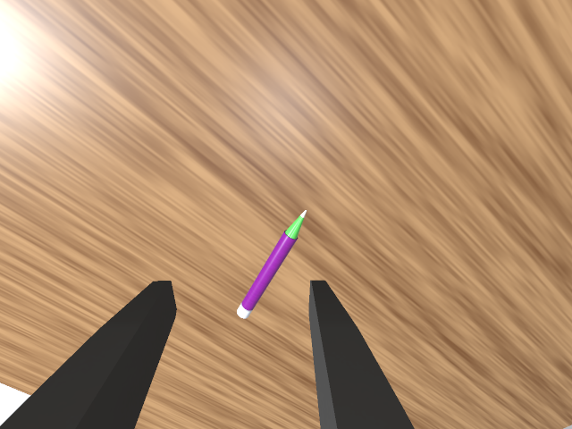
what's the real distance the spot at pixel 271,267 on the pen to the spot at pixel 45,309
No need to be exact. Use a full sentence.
The direct distance between the spot at pixel 271,267 on the pen and the spot at pixel 45,309 works out to 17 centimeters.
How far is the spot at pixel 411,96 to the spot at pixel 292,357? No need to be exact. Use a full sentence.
The 3D distance between the spot at pixel 411,96 and the spot at pixel 292,357 comes to 20 centimeters.
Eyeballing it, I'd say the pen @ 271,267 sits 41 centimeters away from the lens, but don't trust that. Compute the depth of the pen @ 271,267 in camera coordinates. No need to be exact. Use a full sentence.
Seen from the camera, the pen @ 271,267 lies at a depth of 18 centimeters.
